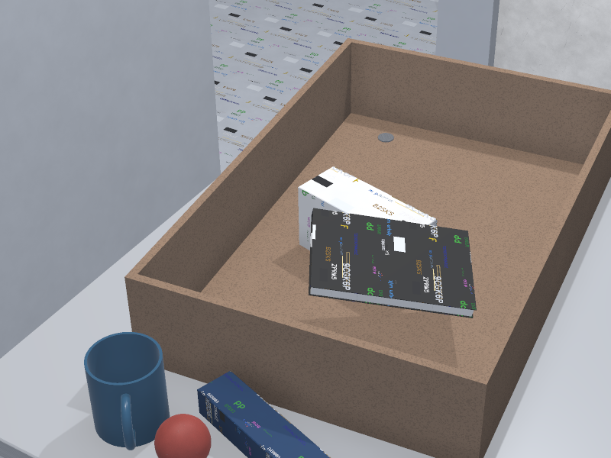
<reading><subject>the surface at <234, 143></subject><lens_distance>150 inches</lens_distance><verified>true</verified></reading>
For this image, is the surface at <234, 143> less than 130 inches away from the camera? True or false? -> False
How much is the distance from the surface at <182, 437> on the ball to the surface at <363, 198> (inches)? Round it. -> About 20 inches
